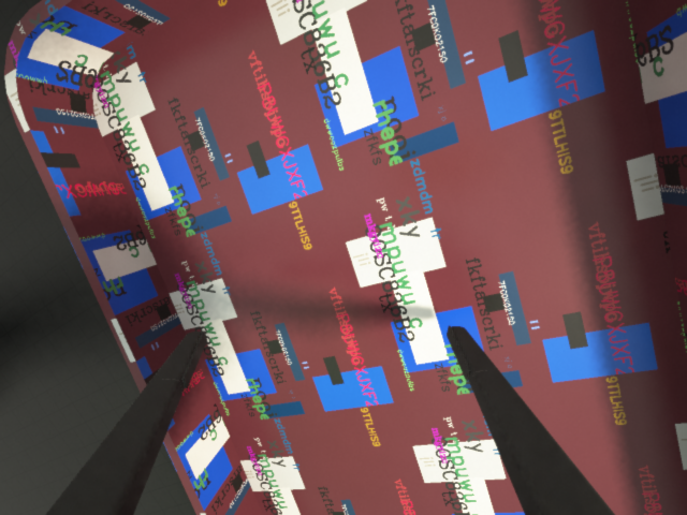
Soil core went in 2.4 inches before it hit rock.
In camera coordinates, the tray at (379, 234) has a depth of 4.8 inches.
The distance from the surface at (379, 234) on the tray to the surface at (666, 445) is 4.7 inches.
